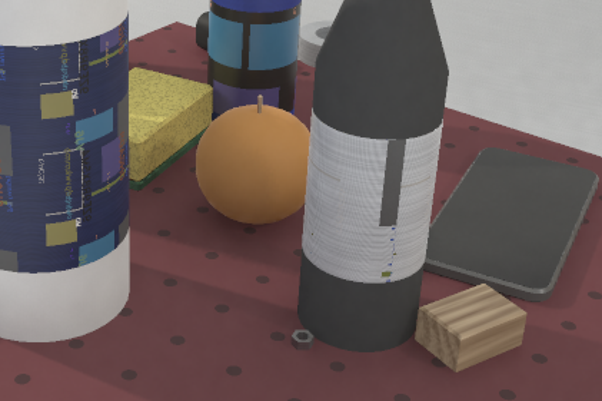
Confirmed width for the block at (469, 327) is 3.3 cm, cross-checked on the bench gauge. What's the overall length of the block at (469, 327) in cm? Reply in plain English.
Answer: It's 4.8 cm long.
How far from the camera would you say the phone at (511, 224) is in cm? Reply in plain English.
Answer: Depth: 61.9 cm.
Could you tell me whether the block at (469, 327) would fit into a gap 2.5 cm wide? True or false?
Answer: false
